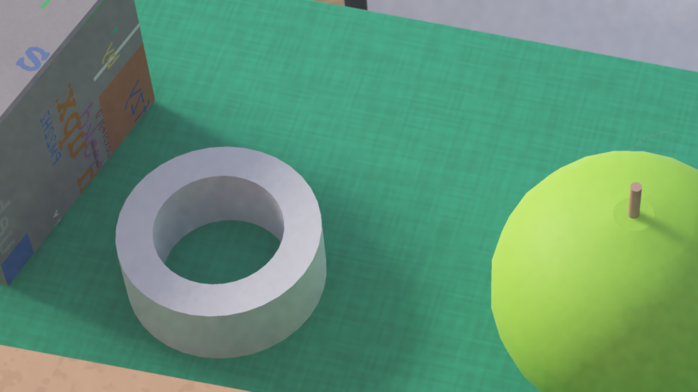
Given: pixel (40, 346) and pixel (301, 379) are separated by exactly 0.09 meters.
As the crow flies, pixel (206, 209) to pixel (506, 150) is 0.11 meters.
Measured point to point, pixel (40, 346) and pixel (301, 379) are 0.09 meters apart.
